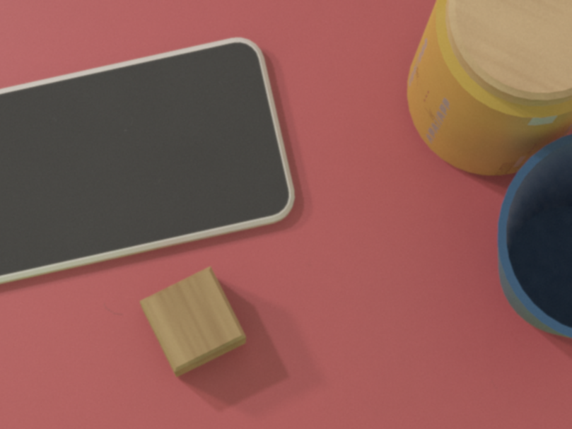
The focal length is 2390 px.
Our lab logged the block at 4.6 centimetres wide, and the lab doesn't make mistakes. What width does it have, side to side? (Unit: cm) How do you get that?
Actual span ~ 4.6 cm (your figure)
So the width is 4.6 cm.
